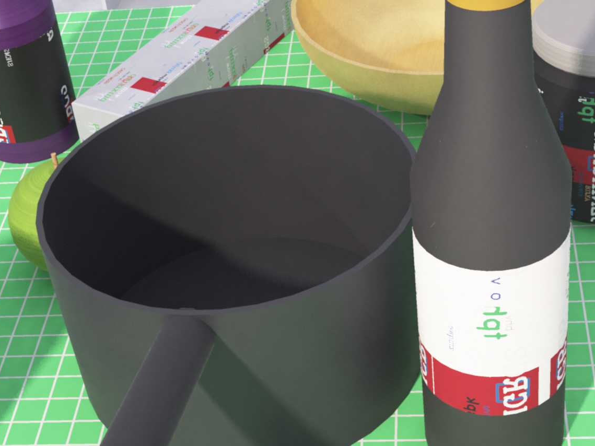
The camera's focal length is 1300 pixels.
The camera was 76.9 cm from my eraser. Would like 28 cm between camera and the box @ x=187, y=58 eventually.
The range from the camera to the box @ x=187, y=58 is 78.7 cm.
